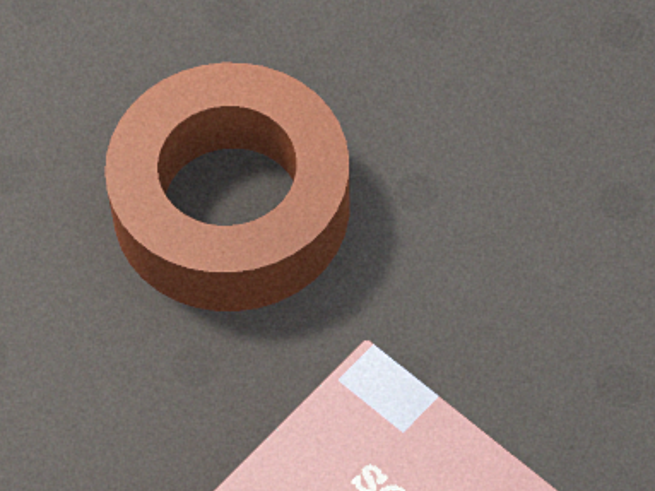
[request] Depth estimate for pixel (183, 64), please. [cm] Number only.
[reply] 60.4
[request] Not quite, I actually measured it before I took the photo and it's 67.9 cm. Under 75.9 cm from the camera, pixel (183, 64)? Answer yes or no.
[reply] yes
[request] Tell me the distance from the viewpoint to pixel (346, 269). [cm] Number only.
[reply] 64.7
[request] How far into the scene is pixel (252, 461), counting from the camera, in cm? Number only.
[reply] 57.9
